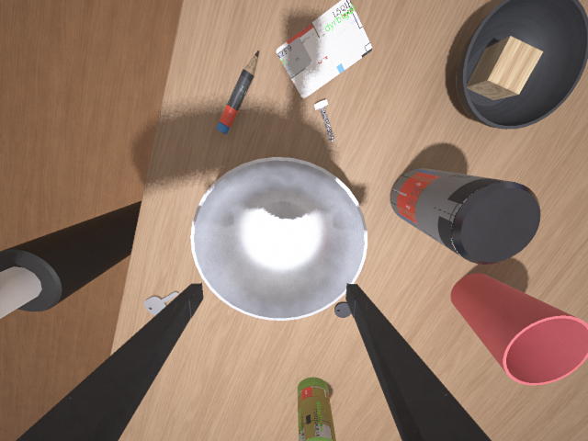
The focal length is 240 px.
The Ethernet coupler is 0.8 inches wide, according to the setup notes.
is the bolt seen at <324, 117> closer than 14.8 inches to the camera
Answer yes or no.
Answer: yes
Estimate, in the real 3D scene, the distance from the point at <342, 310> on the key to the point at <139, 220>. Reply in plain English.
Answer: The Euclidean distance from the point at <342, 310> on the key to the point at <139, 220> measures 11.6 inches.
